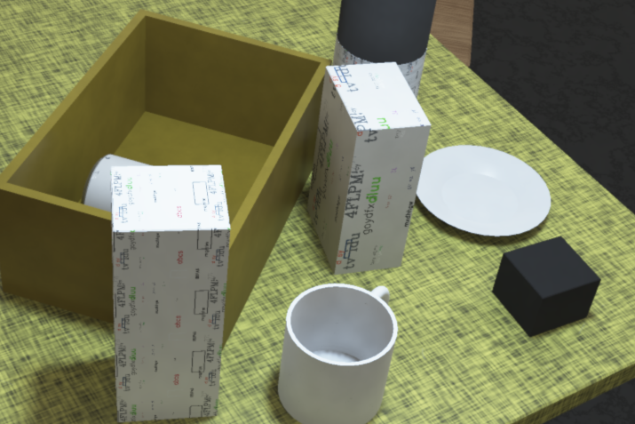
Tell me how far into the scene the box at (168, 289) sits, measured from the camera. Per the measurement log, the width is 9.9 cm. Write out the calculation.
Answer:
Physical span = 9.9 cm (from the question)
Opposite edges: (114, 294), (225, 291)
Span in the image = sqrt((225 - 114)**2 + (294 - 291)**2) = 111 px
Focal length ~ 1120 px
Distance from the camera = focal length * physical span / span in the image = 1120 * 9.9 / 111 = 99.9 cm
